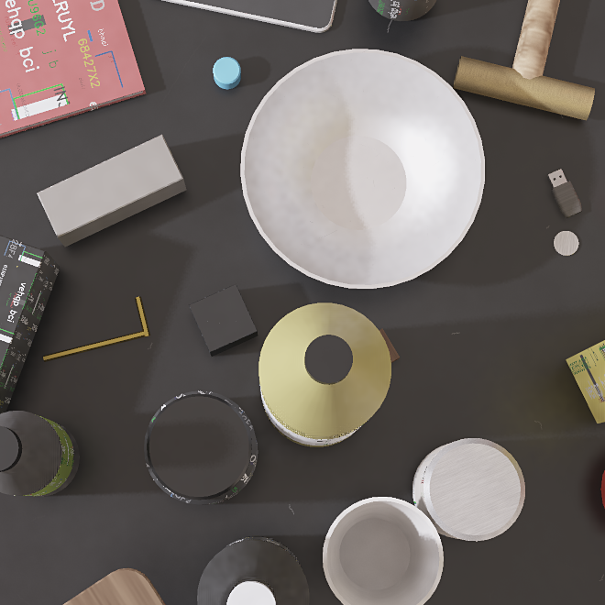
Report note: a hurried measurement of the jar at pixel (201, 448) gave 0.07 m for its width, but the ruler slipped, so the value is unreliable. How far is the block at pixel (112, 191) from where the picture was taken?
1.36 m
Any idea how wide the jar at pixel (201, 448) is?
0.08 m
